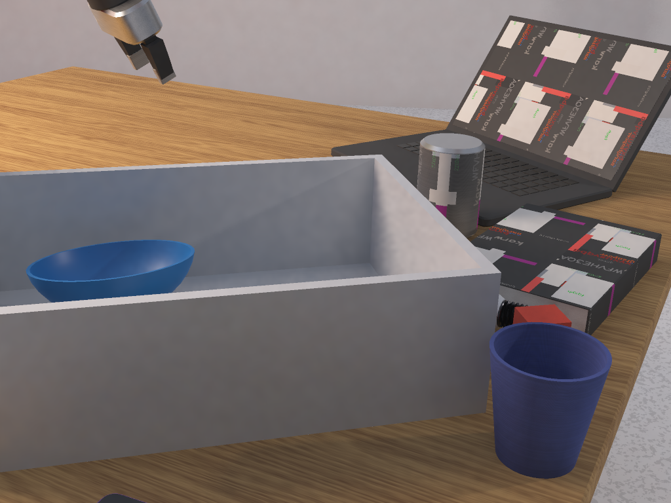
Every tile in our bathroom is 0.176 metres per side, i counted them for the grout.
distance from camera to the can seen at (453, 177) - 0.967 metres
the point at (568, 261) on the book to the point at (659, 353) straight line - 1.305 metres
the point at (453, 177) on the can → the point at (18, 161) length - 0.643 metres
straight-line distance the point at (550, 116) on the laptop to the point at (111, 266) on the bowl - 0.735 metres
